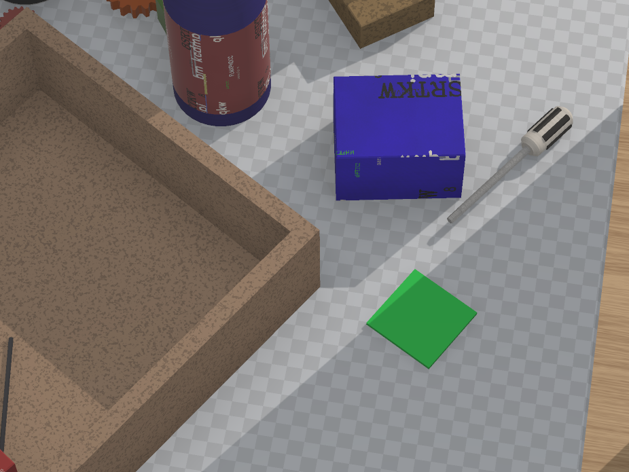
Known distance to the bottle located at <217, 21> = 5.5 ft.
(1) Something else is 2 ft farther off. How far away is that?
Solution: 7.5 ft
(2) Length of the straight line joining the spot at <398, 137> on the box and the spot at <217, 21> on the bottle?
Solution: 0.6 ft
